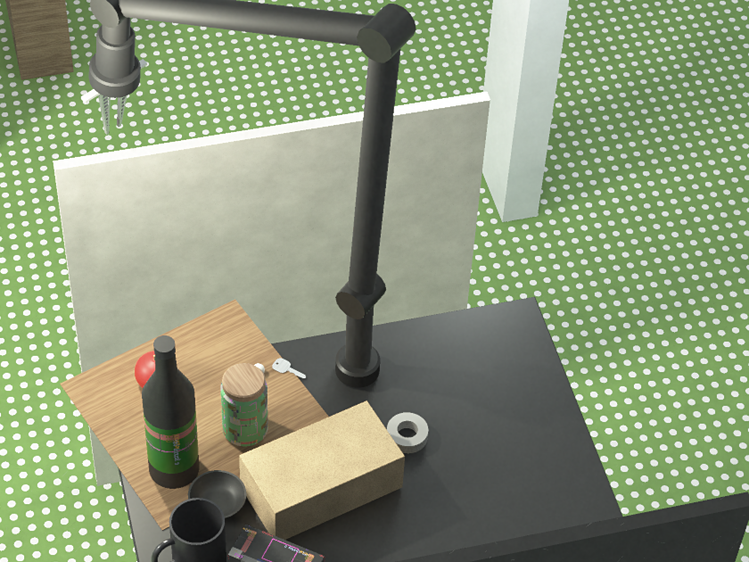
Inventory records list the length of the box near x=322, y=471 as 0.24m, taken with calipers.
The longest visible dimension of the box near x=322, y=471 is 0.24m.
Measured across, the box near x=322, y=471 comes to 0.15m.
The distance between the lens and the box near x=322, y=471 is 2.96m.
